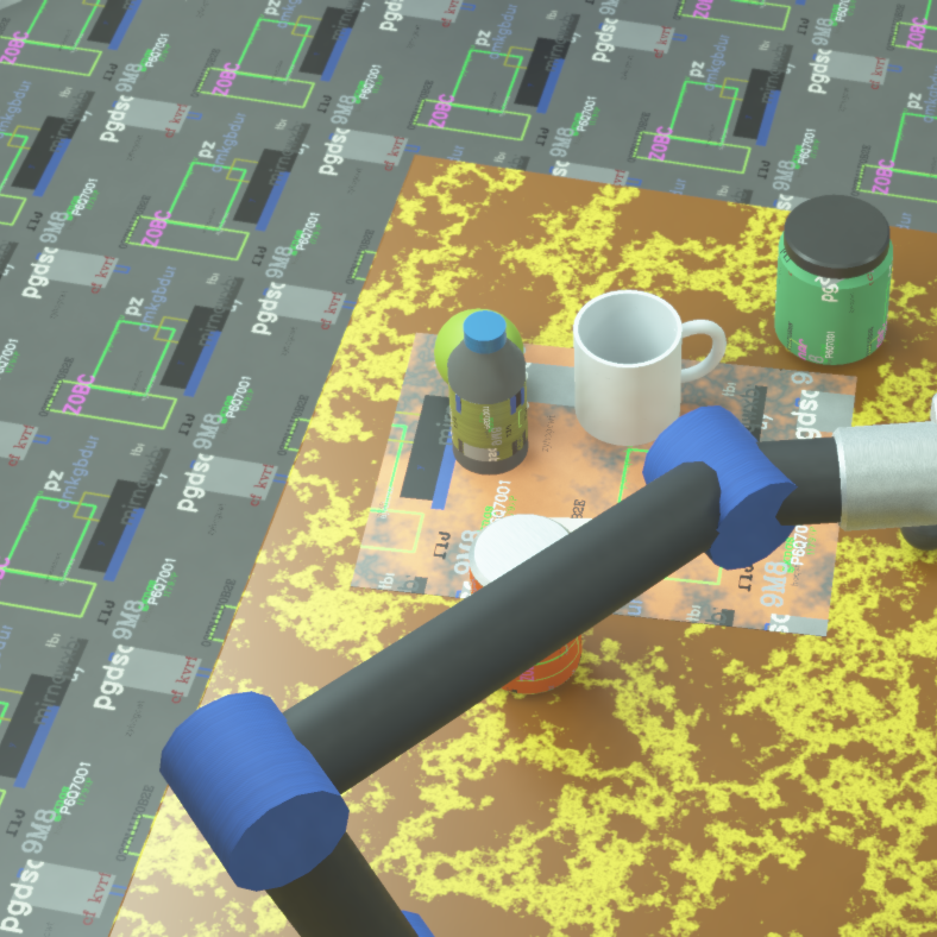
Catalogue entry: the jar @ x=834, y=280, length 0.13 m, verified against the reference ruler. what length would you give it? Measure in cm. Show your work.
Physical span ≈ 13.0 cm (from the question)
There's nothing to calculate: the length is 13.0 cm.
